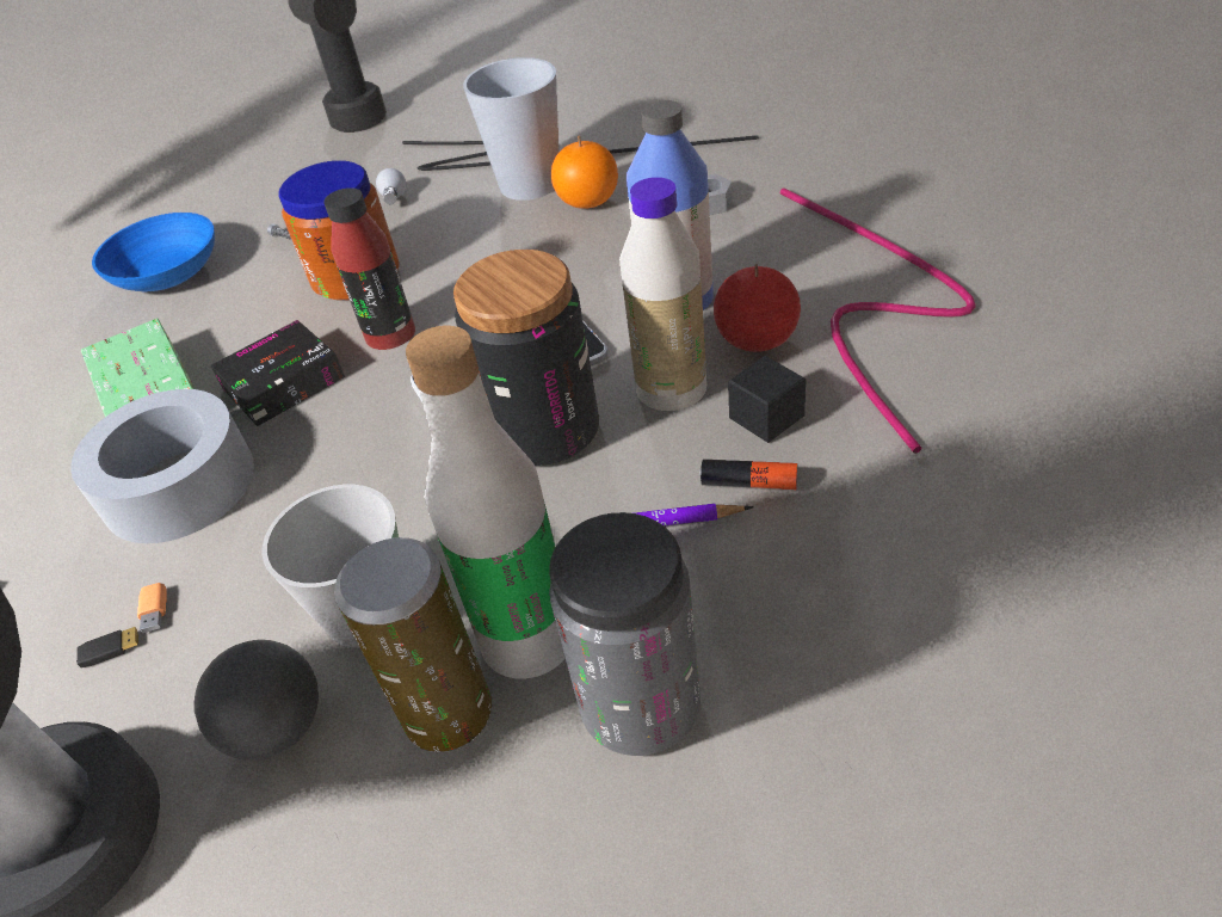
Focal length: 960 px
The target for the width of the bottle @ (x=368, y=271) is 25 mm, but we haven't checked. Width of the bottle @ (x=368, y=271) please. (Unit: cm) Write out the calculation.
Depth ≈ 77.4 cm
Edge pixels: (341, 277), (392, 260)
Size in pixels = √((392 - 341)² + (277 - 260)²) = 54 px
True size = depth · size in pixels / focal length = 77.4 · 54 / 960 = 4.4 cm
